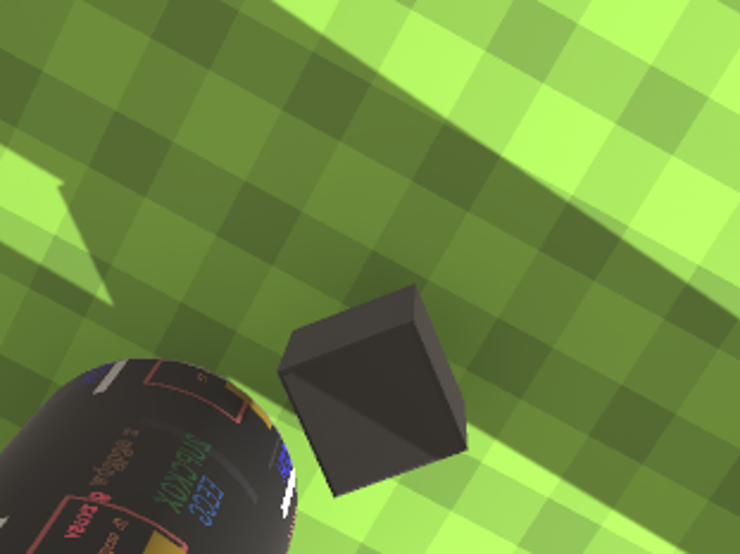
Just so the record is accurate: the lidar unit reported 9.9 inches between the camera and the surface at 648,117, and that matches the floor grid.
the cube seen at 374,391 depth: 9.4 inches.
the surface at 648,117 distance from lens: 9.9 inches.
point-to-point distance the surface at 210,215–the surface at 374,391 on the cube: 2.2 inches.
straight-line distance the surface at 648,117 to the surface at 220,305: 4.1 inches.
